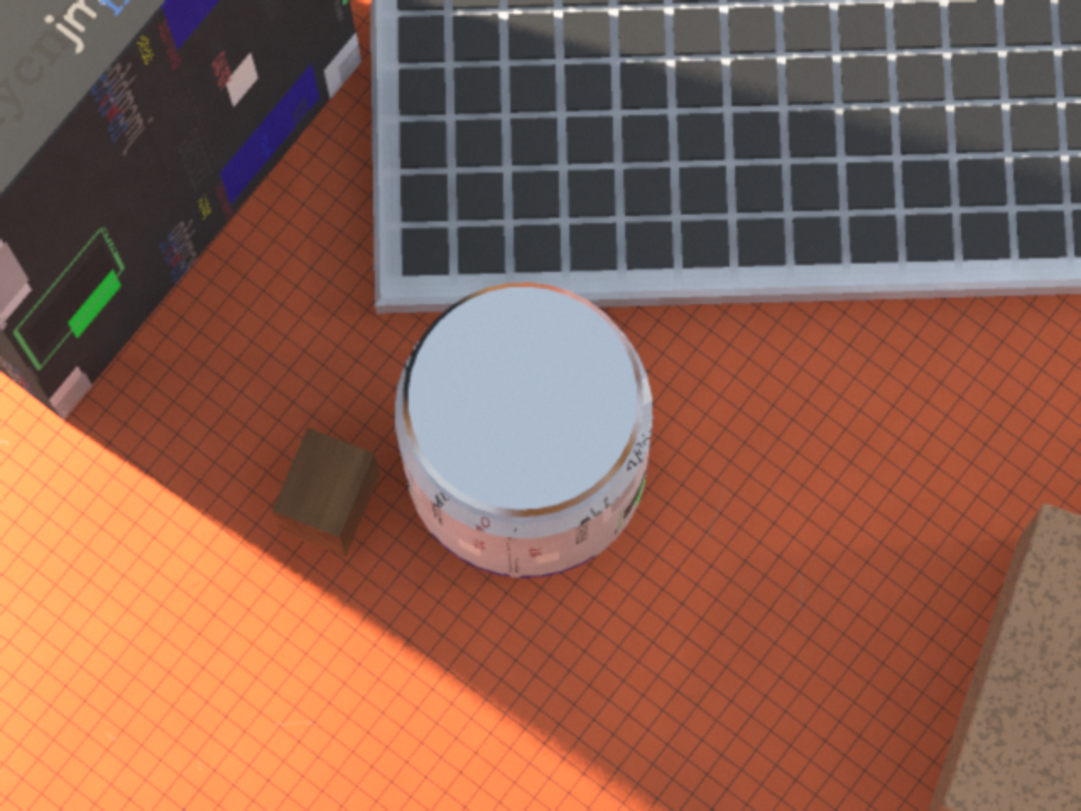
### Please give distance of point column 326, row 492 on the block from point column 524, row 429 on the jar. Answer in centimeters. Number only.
9

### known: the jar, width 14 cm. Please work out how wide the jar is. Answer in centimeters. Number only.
14

